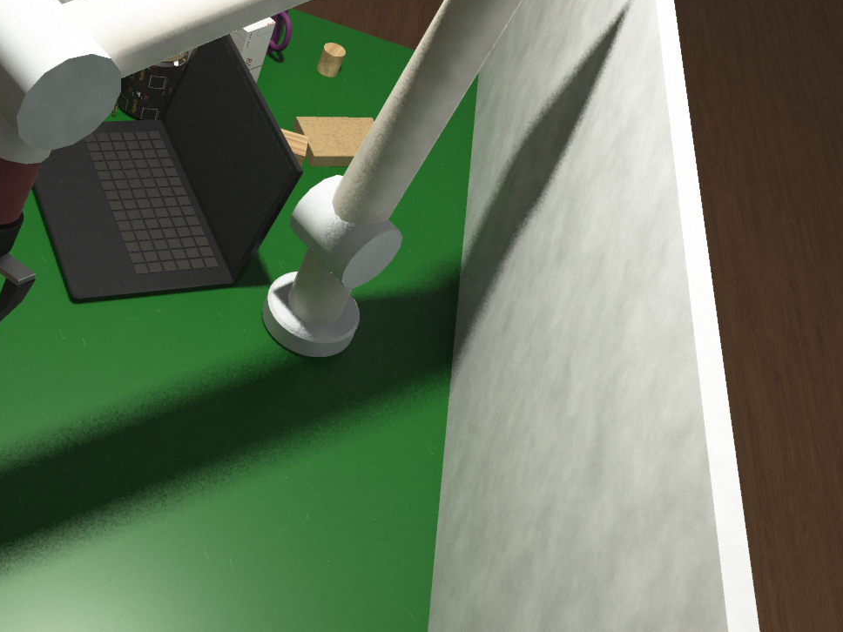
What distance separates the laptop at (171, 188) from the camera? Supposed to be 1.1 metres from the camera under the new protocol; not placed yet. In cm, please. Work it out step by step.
Physical size ≈ 31.9 cm
Opposite edges: (54, 252), (280, 131)
Size in the image = √((280 - 54)² + (252 - 131)²) = 256 px
Focal length ≈ 1230 px
Depth = focal length · physical size / size in the image = 1230 · 31.9 / 256 = 153.3 cm
